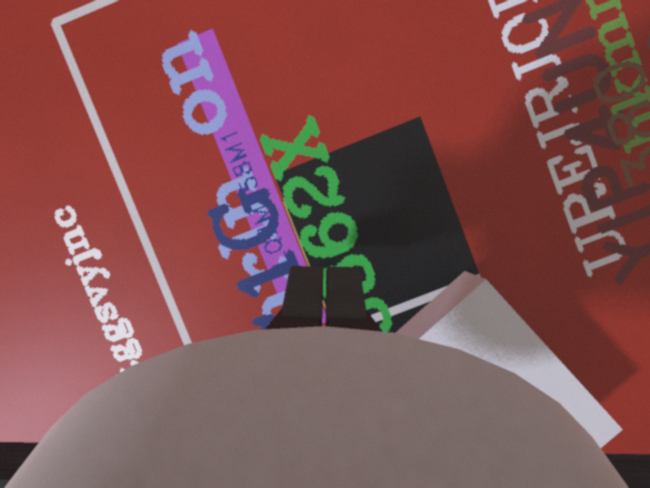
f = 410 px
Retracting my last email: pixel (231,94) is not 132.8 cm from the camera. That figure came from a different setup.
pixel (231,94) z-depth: 12.3 cm
